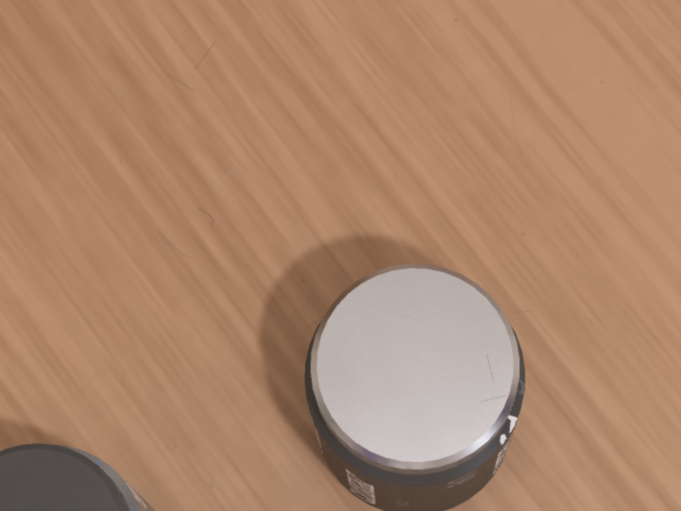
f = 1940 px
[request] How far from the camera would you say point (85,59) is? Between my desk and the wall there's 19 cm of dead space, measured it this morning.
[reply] 73.1 cm
